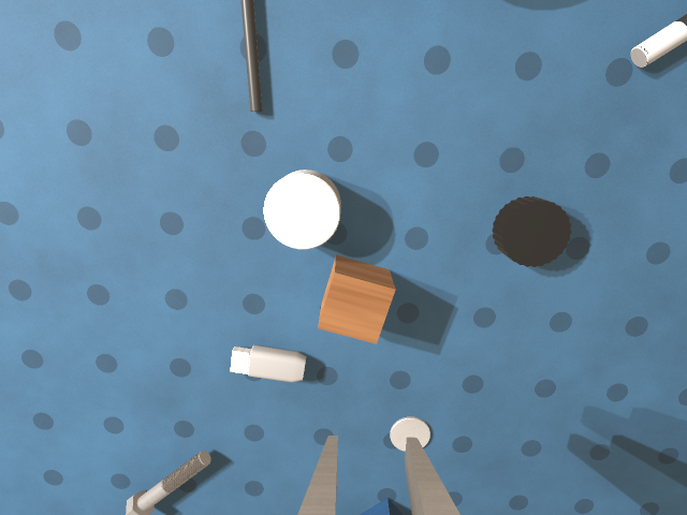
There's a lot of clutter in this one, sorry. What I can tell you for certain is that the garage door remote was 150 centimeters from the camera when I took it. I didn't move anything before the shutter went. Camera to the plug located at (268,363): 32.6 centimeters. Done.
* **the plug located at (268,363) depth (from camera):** 32.6 centimeters
